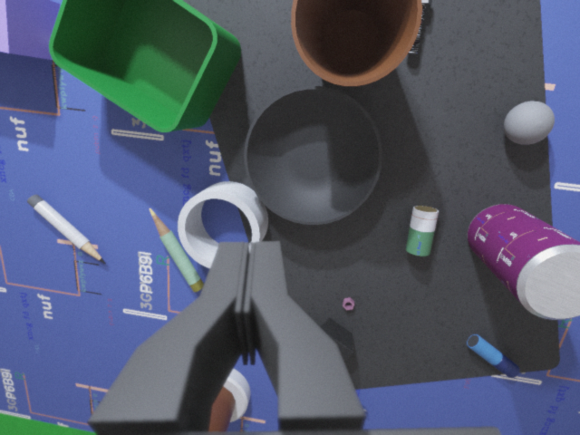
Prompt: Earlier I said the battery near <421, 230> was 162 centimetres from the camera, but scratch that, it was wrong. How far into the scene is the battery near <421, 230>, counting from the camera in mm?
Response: Around 367mm.

